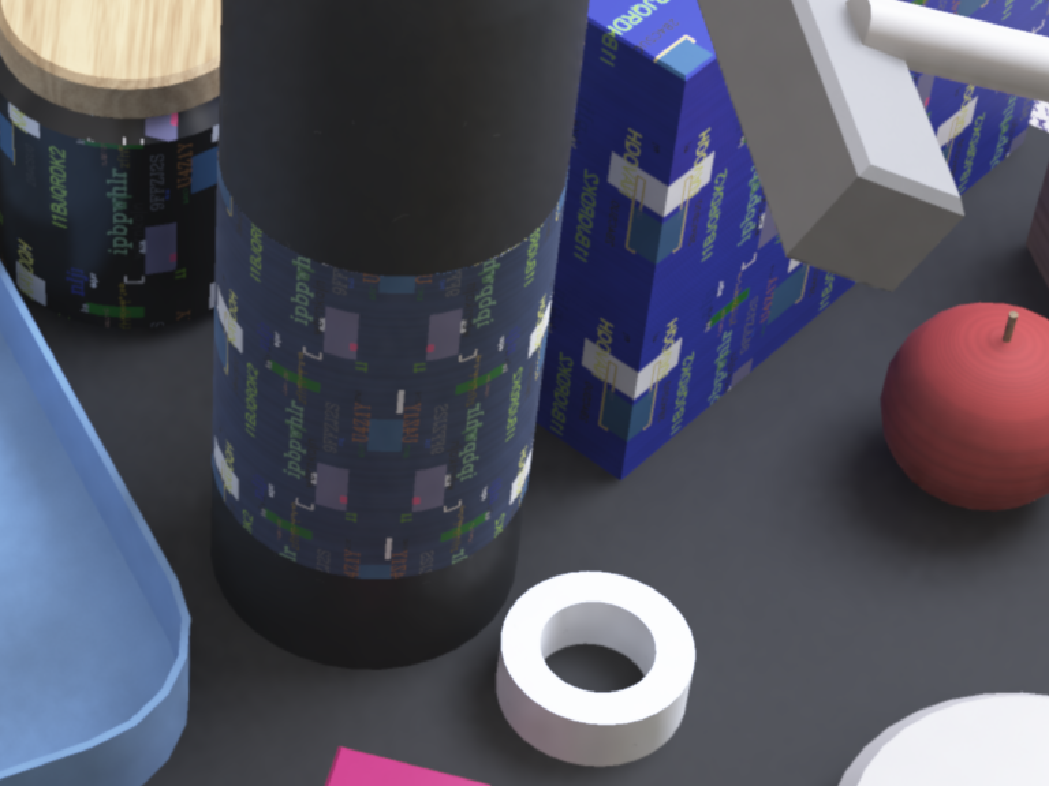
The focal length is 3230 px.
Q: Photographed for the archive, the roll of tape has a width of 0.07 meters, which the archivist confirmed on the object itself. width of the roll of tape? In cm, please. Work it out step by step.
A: Physical size ≈ 7.0 cm (your figure)
There's nothing to calculate: the width is 7.0 cm.
